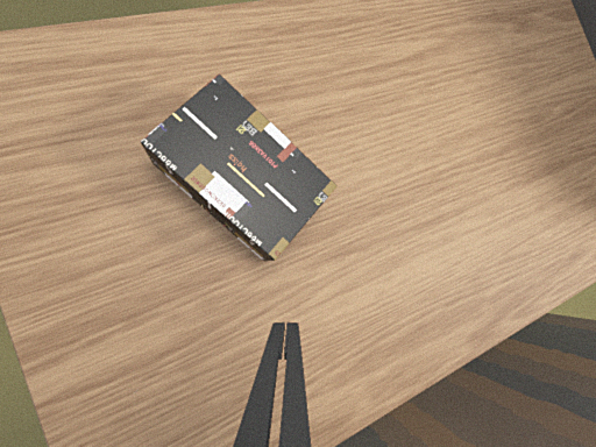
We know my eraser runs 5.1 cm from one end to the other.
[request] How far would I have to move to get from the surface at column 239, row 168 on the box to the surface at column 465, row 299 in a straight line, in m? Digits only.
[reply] 0.343
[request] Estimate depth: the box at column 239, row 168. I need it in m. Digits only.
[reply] 0.286
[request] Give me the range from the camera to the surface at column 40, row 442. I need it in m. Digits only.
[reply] 0.986
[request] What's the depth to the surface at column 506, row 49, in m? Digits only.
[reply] 0.495
